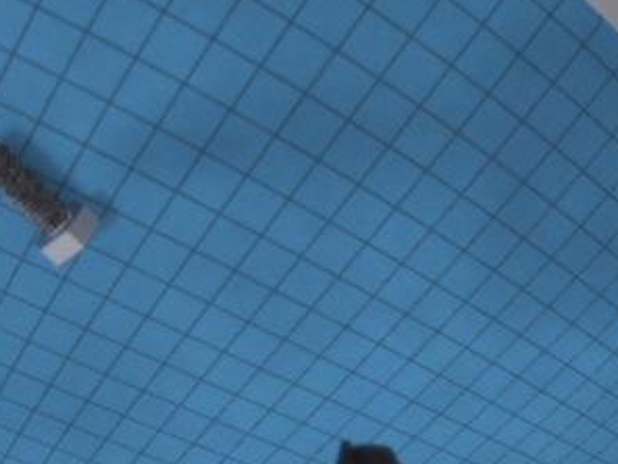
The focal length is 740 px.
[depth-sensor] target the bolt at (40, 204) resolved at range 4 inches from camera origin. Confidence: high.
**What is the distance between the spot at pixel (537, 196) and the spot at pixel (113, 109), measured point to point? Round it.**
3 inches

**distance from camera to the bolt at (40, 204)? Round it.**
4 inches

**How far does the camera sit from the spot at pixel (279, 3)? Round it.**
4 inches

